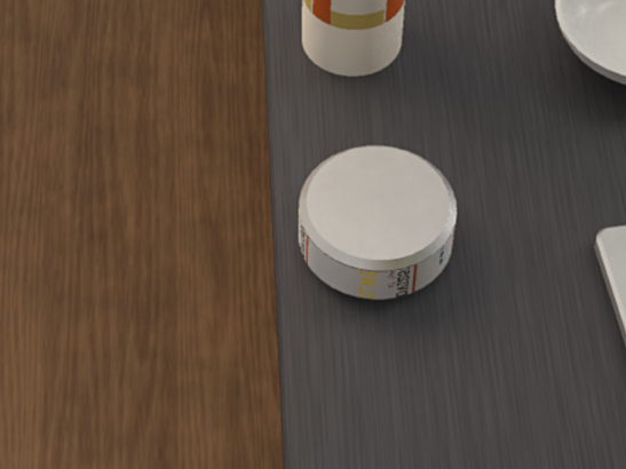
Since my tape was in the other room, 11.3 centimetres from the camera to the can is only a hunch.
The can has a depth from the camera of 98.4 centimetres.
